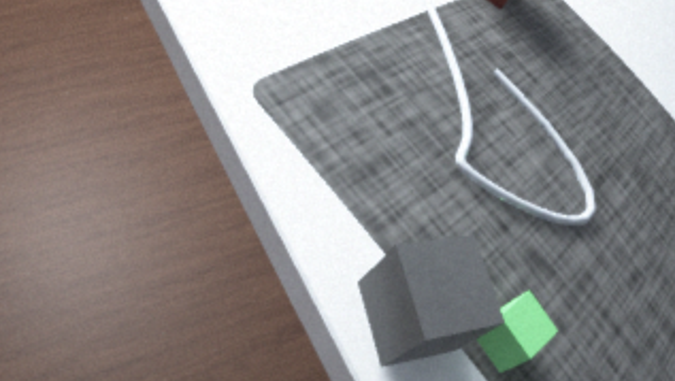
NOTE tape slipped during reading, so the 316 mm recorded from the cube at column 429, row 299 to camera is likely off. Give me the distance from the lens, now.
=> approx. 263 mm
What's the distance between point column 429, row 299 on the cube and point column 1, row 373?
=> approx. 1021 mm
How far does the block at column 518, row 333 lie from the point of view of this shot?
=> approx. 295 mm
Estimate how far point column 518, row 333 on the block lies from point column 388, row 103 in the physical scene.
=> approx. 171 mm
